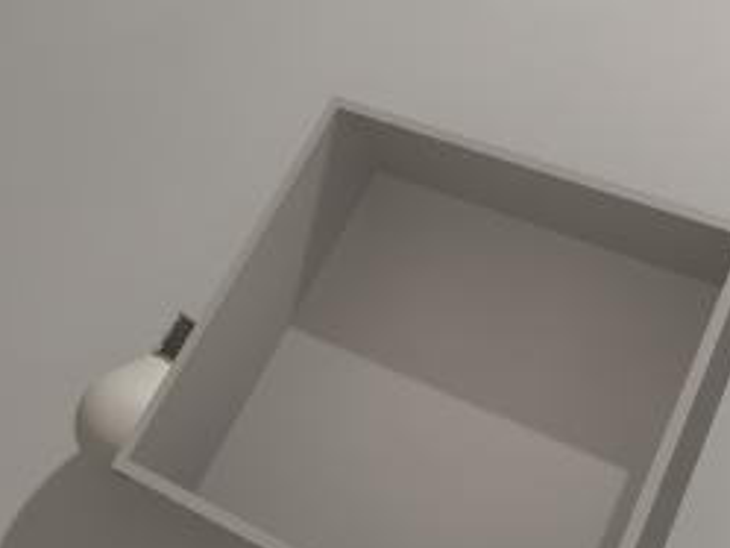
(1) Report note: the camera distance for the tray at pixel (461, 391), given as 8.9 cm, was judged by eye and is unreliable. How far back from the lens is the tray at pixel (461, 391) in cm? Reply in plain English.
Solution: About 25.4 cm from the camera.
